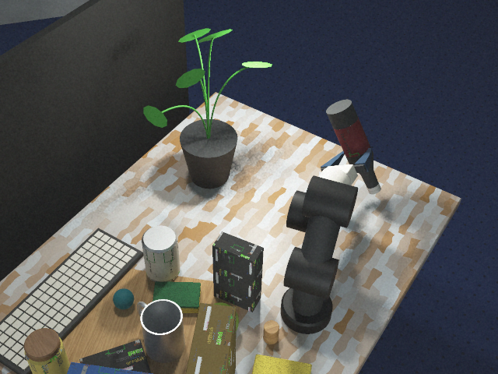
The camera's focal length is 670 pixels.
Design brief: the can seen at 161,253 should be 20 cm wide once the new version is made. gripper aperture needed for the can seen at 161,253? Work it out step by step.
Distance from the camera ≈ 138.7 cm
Edge pixels: (144, 255), (178, 252)
Size in pixels = √((178 − 144)² + (255 − 252)²) = 34 px
Real size = distance from the camera × size in pixels ÷ focal length = 138.7 × 34 ÷ 670 = 7.0 cm
